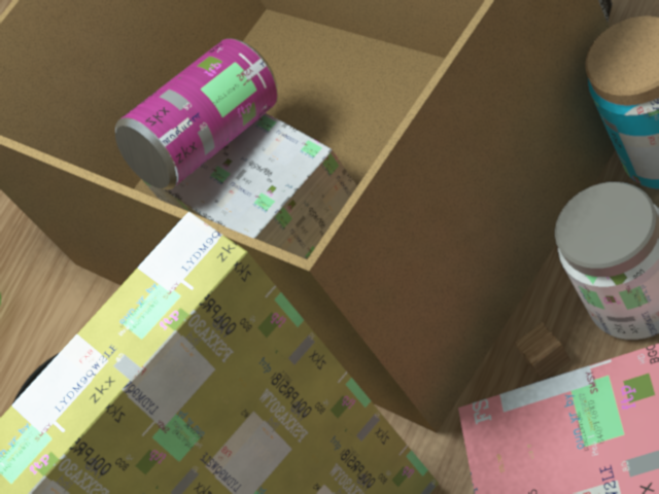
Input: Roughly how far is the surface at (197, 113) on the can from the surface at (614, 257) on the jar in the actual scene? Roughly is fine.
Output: Around 35 cm
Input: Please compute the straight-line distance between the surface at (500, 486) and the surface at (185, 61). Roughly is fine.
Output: Around 52 cm
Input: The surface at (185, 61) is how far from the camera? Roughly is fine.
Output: Around 133 cm
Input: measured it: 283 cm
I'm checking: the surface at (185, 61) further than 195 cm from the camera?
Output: Yes
